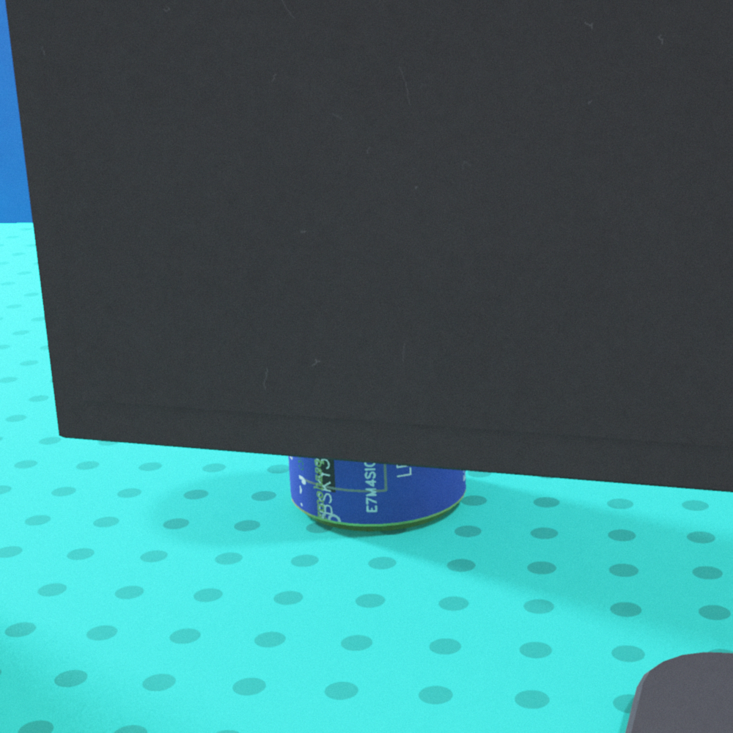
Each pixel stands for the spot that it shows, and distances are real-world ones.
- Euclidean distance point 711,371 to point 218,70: 5.3 inches
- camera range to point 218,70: 12.6 inches
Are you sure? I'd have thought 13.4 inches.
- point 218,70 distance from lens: 12.6 inches
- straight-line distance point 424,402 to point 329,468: 8.2 inches
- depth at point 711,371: 12 inches
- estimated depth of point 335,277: 12.9 inches
